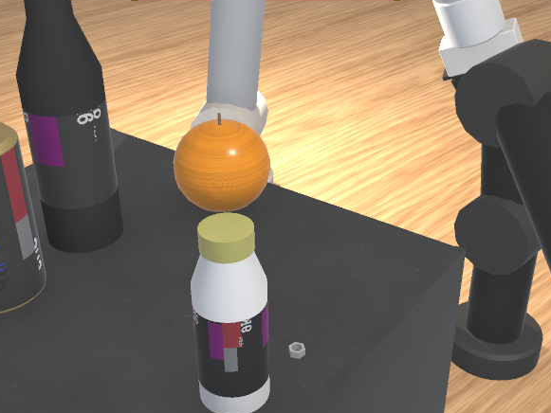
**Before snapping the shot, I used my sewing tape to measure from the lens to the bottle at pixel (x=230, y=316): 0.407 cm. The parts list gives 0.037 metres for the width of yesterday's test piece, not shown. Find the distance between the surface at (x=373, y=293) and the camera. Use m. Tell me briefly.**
It's about 0.544 metres away.

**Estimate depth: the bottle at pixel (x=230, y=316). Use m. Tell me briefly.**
0.407 cm can't be right. It looks like about 0.407 metres.

